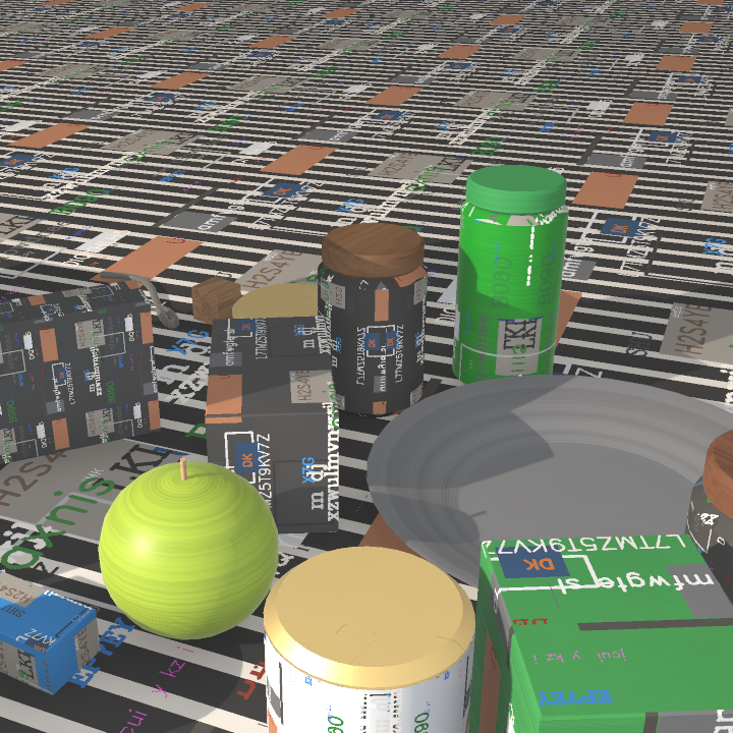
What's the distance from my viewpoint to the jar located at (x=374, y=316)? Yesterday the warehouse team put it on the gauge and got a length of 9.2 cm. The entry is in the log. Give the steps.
Physical span ≈ 9.2 cm (from the question)
Edges: (372, 223), (372, 416)
Span in pixels = 416 - 223 = 193 px
Focal length ≈ 1070 px
Distance = focal length × physical span / span in pixels = 1070 × 9.2 / 193 = 51.0 cm
